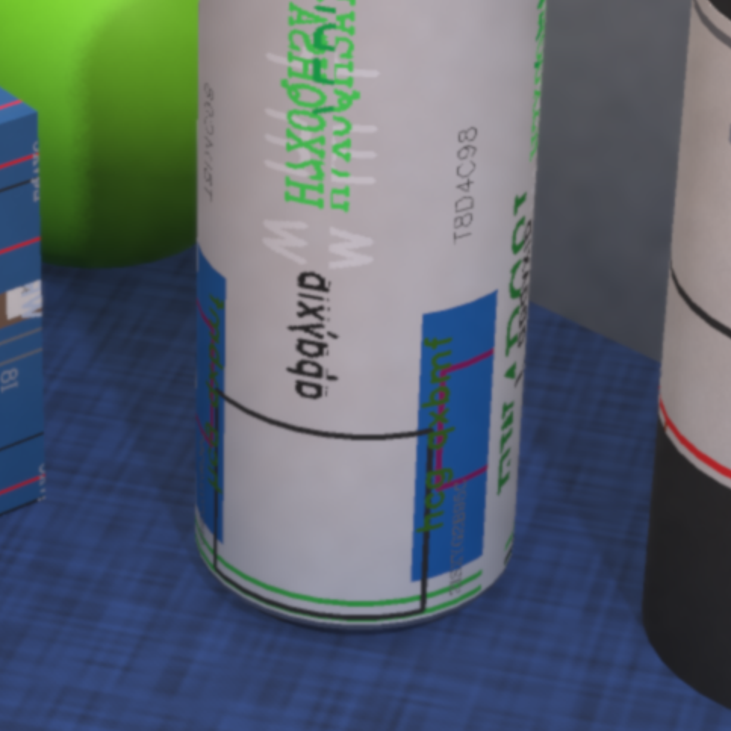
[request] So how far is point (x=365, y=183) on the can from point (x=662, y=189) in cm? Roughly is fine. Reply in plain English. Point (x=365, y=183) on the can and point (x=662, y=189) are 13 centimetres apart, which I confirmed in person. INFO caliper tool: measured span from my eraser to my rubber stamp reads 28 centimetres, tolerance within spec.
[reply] 13 centimetres
